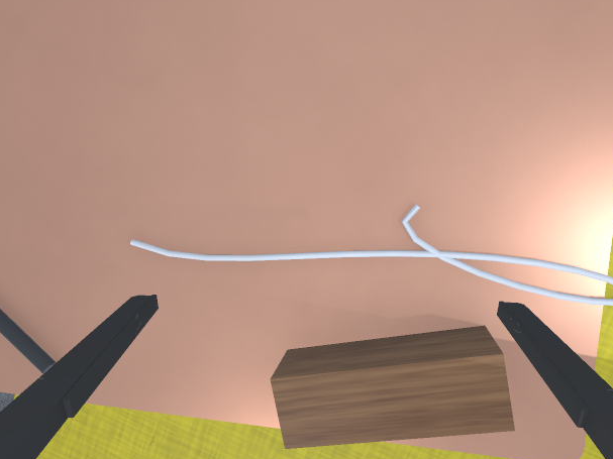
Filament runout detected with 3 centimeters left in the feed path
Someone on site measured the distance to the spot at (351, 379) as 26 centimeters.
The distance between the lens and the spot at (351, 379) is 26 centimeters.
